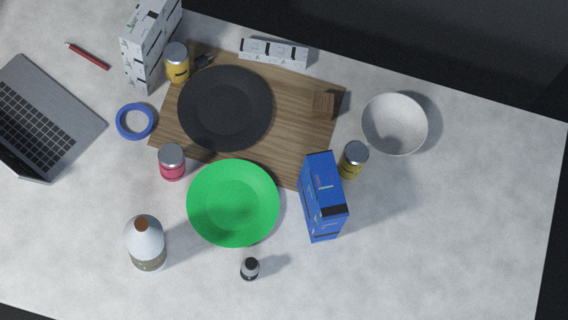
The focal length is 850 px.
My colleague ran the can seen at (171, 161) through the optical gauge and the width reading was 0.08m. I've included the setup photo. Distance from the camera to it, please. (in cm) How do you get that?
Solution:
Physical size = 8.0 cm (from the question)
Opposite edges: (158, 163), (184, 160)
Apparent size = √((184 − 158)² + (163 − 160)²) = 26 px
Depth = focal length × physical size / apparent size = 850 × 8.0 / 26 = 261.5 cm
